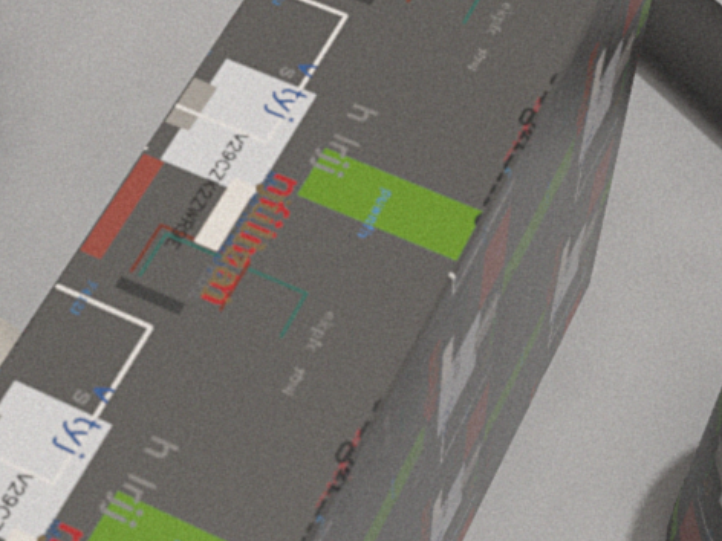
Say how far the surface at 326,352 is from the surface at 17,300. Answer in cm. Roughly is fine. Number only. 21
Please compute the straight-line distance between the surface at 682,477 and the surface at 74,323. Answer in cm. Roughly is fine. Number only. 21
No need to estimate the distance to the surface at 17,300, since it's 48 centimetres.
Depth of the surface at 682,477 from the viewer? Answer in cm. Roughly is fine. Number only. 45
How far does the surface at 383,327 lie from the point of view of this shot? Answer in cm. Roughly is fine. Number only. 28
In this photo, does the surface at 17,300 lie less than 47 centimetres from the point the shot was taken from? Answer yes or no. No.
